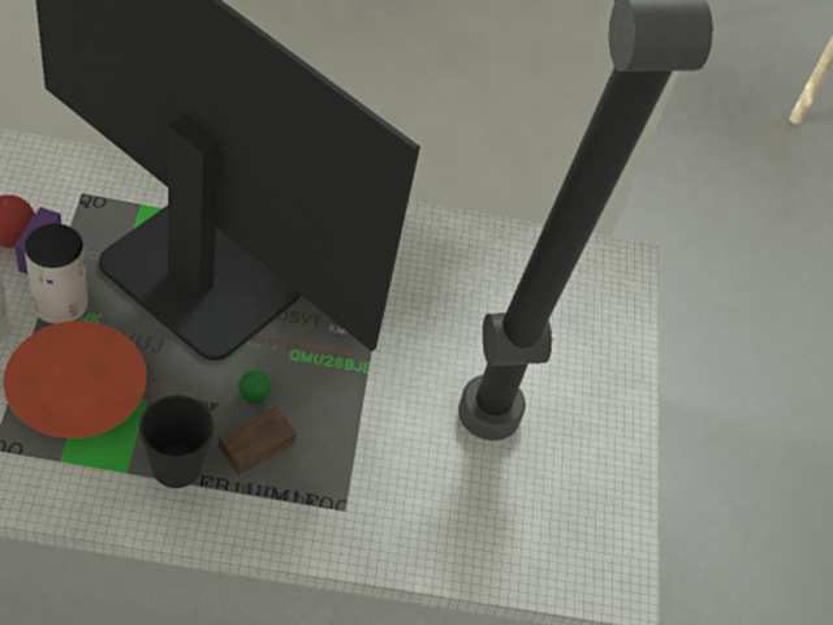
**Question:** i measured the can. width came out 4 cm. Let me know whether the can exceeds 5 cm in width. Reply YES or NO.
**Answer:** NO.

